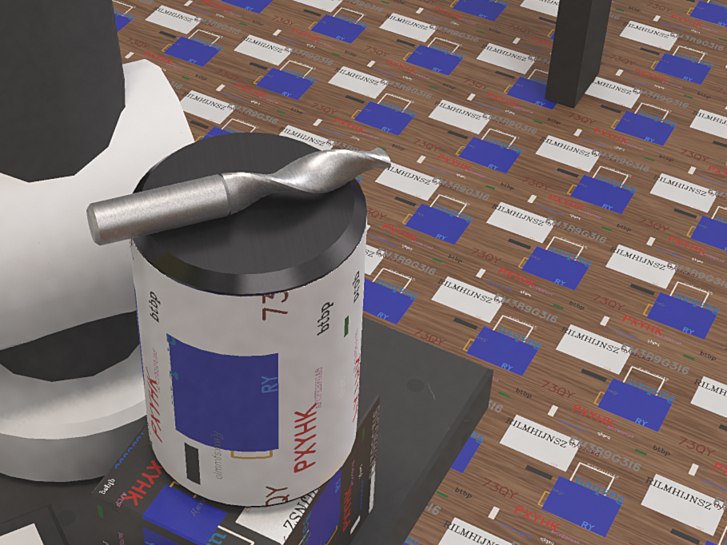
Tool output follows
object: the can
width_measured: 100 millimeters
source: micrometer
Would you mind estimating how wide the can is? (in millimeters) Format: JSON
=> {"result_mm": 100}
